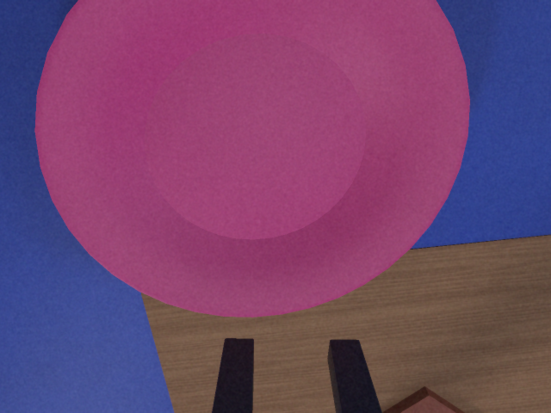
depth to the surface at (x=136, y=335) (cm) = 25.4
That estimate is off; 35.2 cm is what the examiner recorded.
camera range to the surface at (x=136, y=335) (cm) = 35.2
